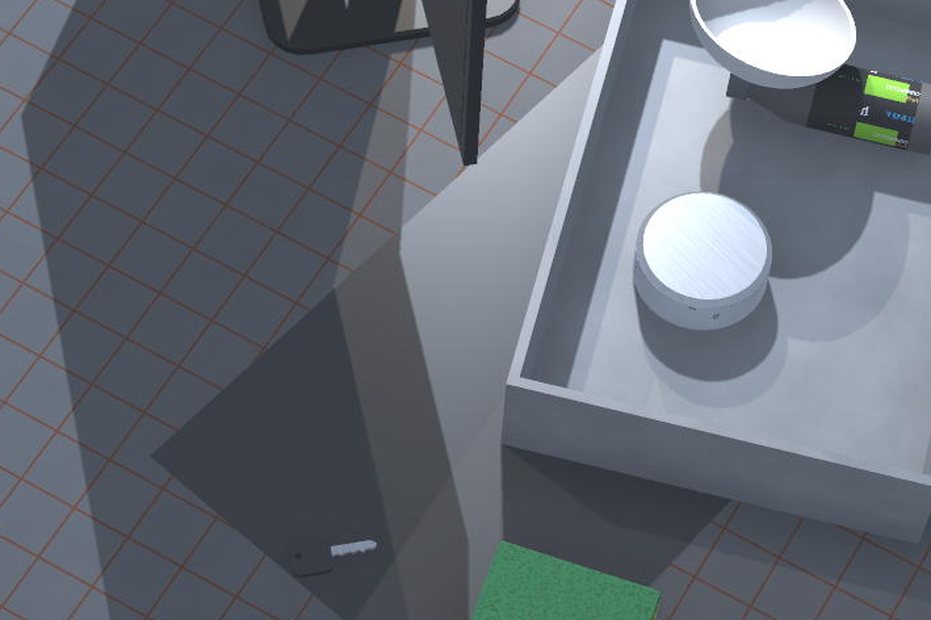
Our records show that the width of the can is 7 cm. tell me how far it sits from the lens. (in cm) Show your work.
Physical span = 7.0 cm (given)
Endpoints: (636, 245), (766, 275)
Apparent span = √((766 - 636)² + (275 - 245)²) = 133 px
Focal length ≈ 2970 px
Distance = focal length · physical span / apparent span = 2970 · 7.0 / 133 = 156.3 cm
